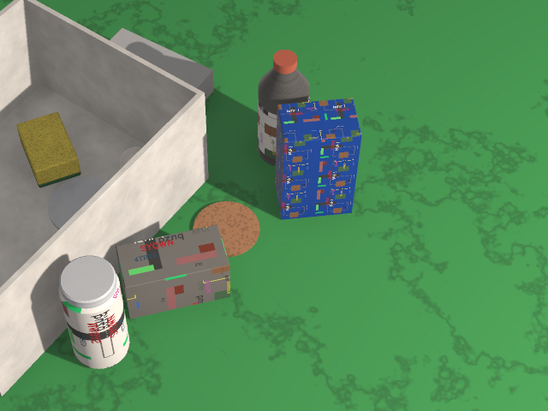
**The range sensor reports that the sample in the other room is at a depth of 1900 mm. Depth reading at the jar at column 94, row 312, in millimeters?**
1198

